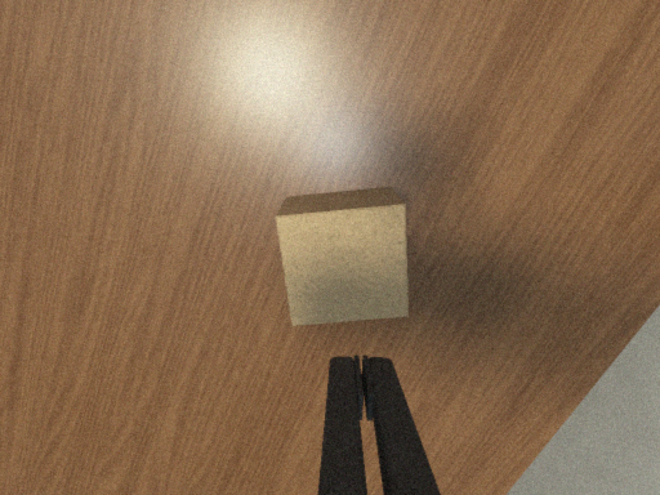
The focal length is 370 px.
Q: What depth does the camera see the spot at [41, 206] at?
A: 22.2 cm
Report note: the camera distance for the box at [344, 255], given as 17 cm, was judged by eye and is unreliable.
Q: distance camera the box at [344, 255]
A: 18.1 cm
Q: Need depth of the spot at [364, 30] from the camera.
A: 19.1 cm
